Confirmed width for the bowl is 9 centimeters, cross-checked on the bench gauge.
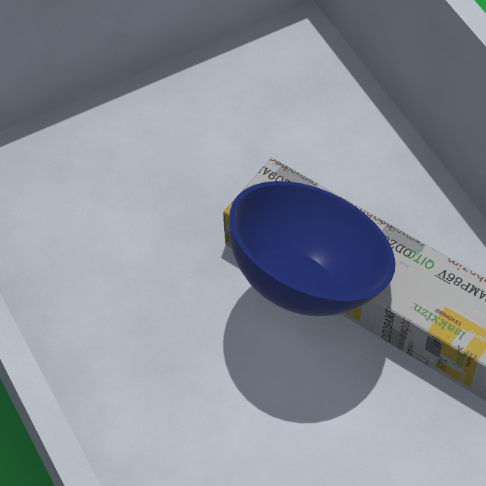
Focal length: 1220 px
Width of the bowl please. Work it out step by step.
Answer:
Real span = 9.0 cm (from the question)
Answer: 9.0 cm
